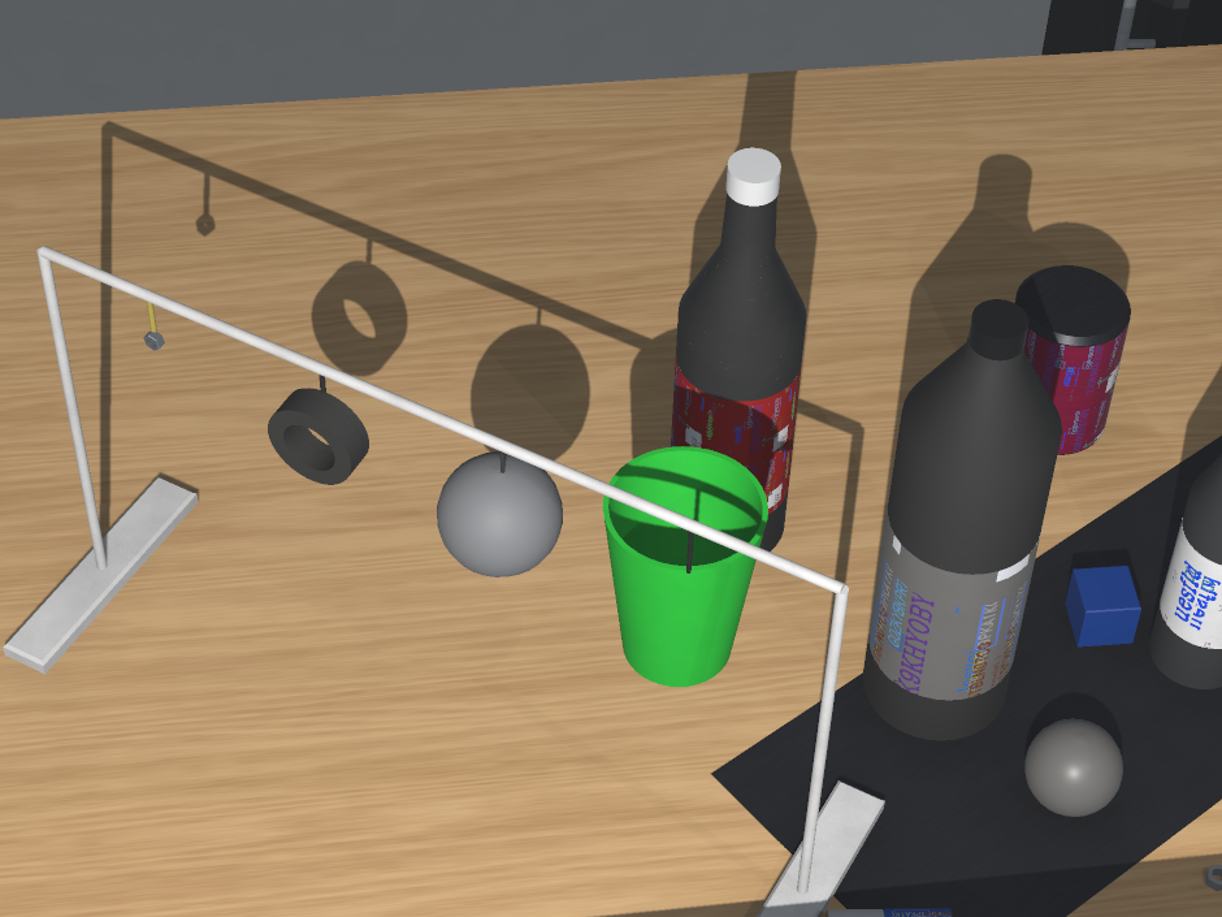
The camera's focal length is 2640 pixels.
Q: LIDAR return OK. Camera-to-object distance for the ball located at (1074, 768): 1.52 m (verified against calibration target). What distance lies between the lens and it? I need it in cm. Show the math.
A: Depth ≈ 152.0 cm (given)
There's nothing to calculate: the depth is 152.0 cm.
